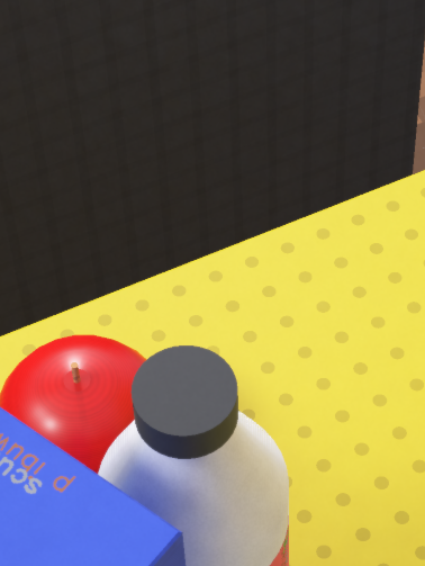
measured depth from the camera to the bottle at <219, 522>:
54.3 cm
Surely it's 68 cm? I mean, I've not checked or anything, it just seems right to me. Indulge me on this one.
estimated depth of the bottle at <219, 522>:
54.3 cm
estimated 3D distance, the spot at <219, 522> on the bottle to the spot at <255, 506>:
1.3 cm
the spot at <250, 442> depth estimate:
54.7 cm
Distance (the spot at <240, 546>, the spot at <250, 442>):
3.1 cm
